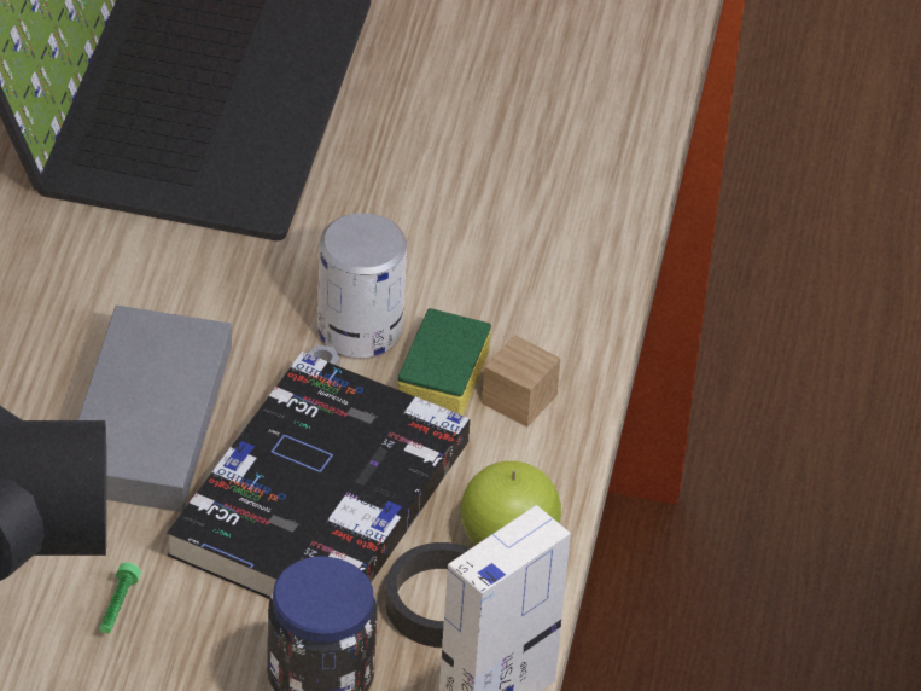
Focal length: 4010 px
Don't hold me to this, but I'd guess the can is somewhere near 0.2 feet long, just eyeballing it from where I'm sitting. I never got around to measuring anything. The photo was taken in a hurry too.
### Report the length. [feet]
0.4

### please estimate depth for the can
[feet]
11.1

